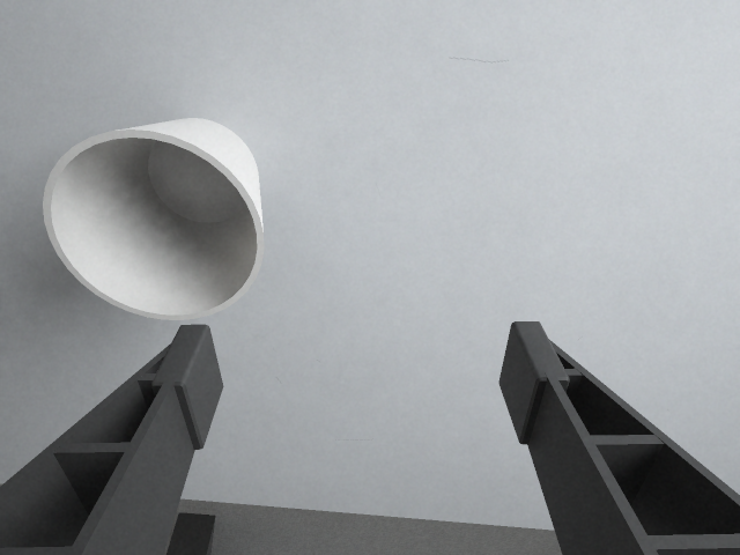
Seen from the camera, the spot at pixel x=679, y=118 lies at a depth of 26.3cm.
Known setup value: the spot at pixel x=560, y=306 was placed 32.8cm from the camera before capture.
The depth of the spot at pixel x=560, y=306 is 32.8cm.
